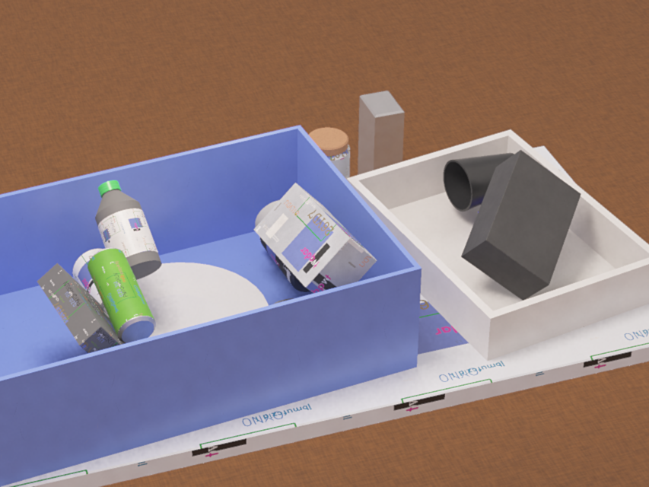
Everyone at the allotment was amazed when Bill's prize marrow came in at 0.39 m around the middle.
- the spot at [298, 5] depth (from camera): 5.47 m.
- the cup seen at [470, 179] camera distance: 2.83 m.
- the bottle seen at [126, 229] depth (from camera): 2.58 m.
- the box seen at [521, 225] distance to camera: 2.7 m.
